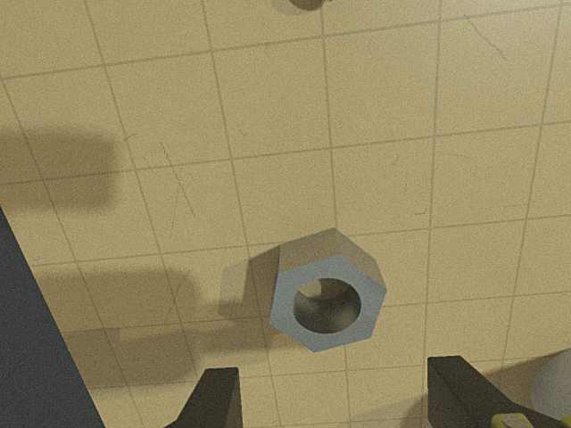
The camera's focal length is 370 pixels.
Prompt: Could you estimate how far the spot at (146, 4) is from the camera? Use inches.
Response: Roughly 4.4 in

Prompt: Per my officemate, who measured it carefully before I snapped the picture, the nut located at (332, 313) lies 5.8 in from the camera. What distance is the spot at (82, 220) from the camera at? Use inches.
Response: Roughly 5.6 in

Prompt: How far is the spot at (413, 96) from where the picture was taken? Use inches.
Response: Roughly 4.8 in

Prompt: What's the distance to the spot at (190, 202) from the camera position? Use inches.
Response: Roughly 5.5 in

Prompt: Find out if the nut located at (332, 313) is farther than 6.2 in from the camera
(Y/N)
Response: N

